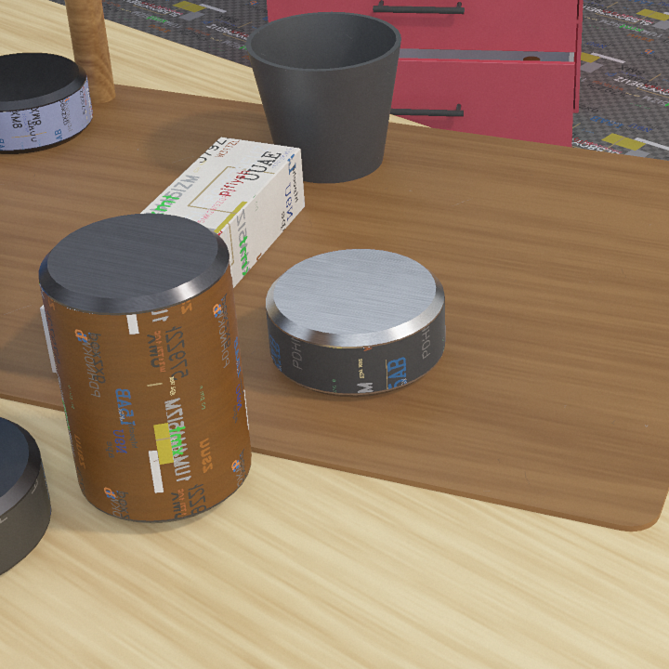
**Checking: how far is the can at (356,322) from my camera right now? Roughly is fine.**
Around 66 centimeters.

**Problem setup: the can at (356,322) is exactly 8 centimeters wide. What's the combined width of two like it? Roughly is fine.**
16 centimeters.

